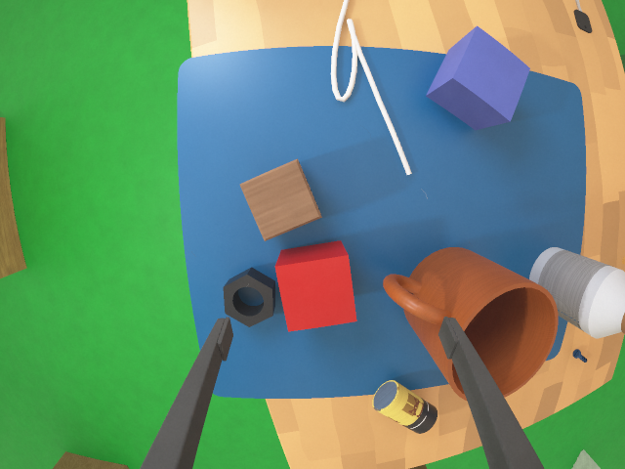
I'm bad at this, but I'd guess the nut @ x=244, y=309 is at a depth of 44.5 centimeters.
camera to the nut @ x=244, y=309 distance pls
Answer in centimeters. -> Around 24.6 centimeters
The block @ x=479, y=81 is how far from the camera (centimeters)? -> Around 17.5 centimeters
